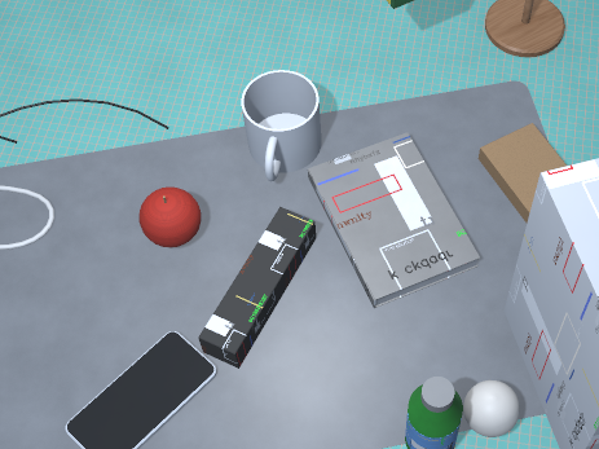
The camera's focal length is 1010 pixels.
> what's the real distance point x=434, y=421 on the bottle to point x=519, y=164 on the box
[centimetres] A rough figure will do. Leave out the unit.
37
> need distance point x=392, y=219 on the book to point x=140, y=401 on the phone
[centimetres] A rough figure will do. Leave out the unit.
34
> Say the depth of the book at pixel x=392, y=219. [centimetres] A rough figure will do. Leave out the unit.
113
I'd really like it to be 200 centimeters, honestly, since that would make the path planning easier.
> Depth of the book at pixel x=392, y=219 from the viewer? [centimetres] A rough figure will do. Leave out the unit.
113
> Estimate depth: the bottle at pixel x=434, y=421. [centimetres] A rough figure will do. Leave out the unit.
92
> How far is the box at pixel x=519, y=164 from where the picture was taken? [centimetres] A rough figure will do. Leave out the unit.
115
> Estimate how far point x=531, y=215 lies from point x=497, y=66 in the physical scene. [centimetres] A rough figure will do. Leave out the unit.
40
